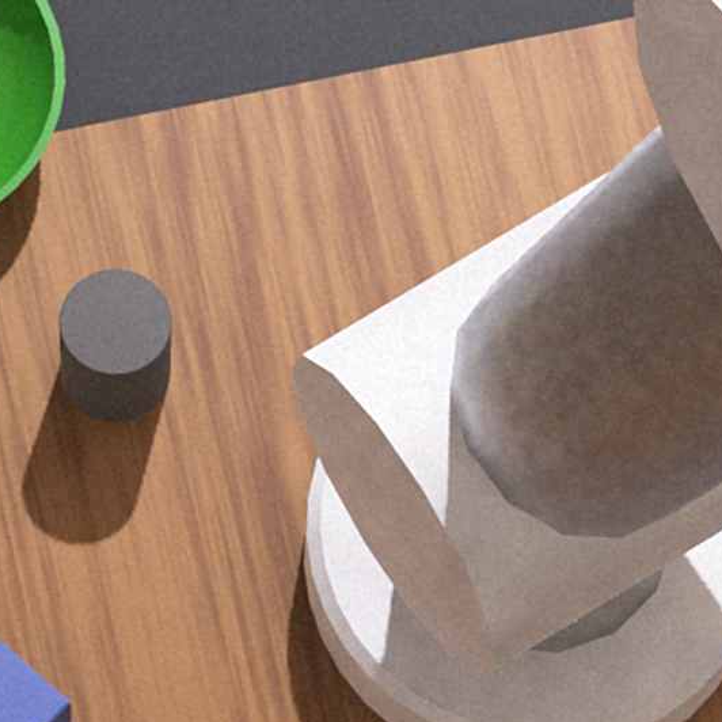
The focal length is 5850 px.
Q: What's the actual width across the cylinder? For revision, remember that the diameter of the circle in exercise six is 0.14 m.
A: 0.03 m
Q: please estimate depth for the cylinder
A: 1.75 m
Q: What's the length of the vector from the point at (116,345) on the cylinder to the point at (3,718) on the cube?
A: 0.12 m
